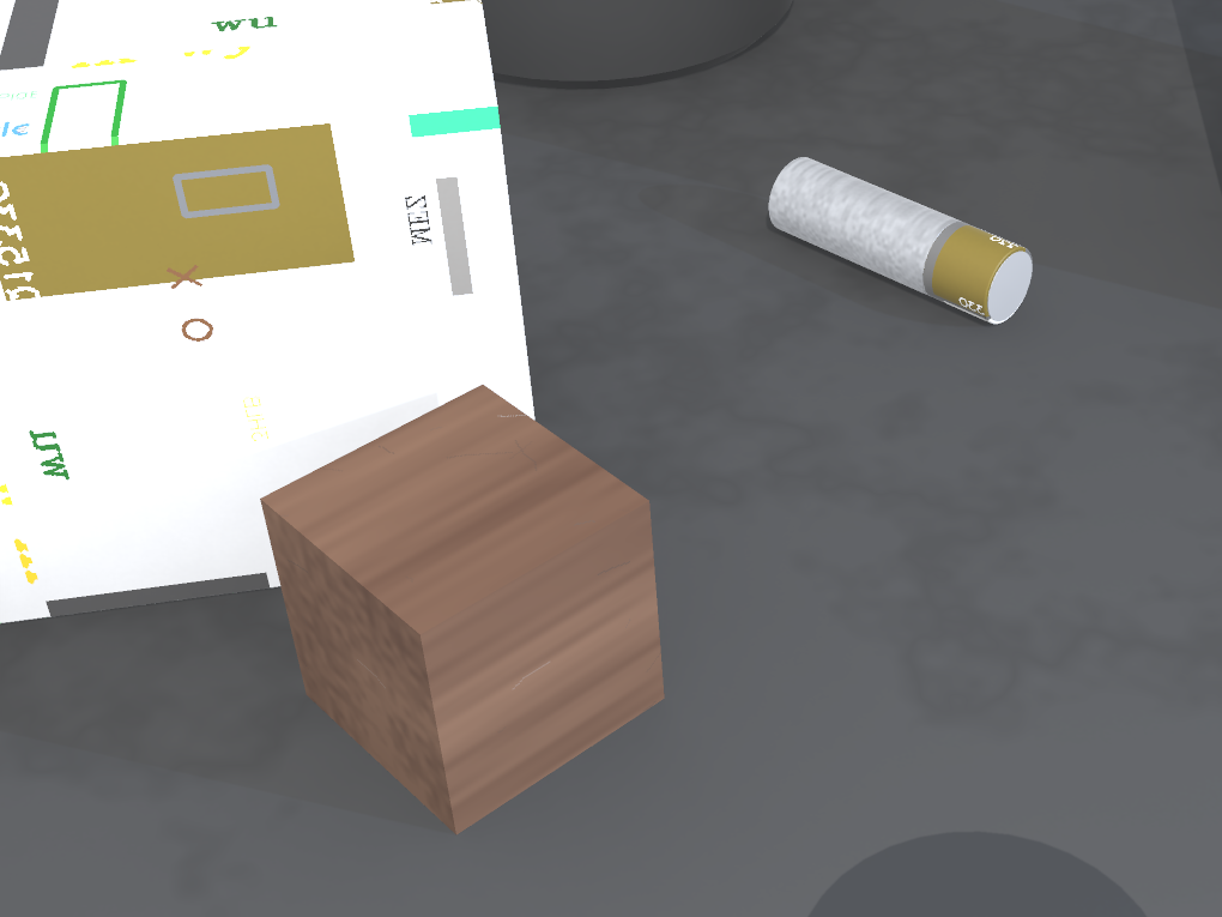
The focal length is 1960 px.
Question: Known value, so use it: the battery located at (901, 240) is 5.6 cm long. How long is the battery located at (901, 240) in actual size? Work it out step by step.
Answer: Actual size ~ 5.6 cm, as given
So the length is 5.6 cm.
